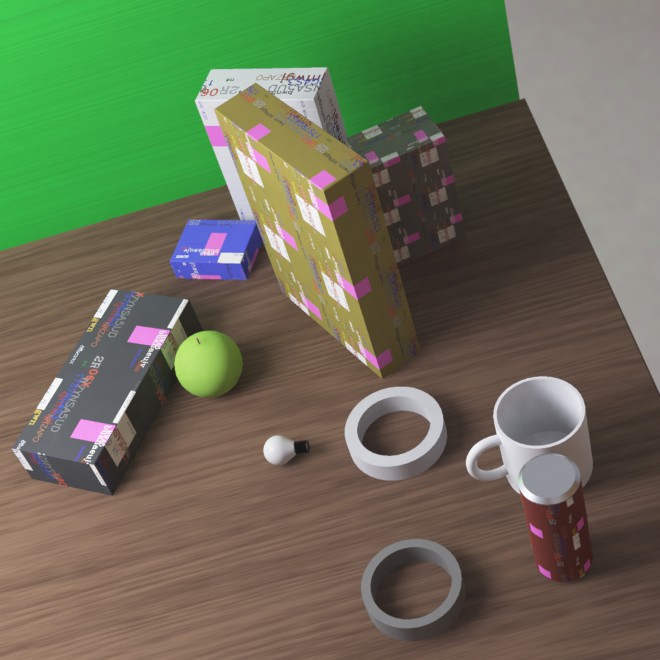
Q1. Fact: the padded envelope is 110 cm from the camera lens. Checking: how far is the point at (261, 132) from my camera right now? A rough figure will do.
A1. 128 cm from the camera.

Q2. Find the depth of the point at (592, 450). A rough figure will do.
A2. About 127 cm.

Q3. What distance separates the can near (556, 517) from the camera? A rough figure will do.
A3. Roughly 110 cm from the viewpoint.

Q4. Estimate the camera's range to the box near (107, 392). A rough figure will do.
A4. Its depth is about 140 cm.

